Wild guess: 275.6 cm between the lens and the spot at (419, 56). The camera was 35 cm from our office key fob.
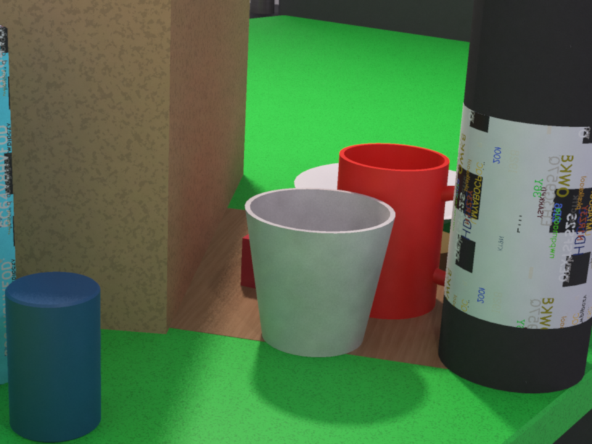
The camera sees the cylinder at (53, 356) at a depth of 50.1 cm.
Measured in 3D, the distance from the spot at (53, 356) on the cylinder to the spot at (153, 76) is 18 cm.
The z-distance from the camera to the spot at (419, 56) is 177.7 cm.
